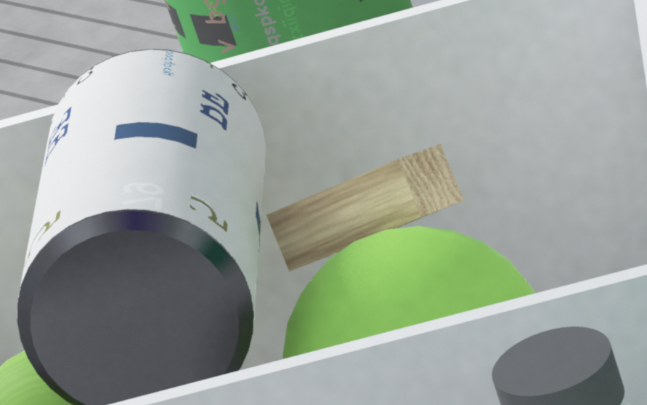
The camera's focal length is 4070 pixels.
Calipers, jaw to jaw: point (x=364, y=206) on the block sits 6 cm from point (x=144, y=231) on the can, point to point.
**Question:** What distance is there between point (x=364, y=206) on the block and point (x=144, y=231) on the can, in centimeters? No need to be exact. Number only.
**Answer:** 6

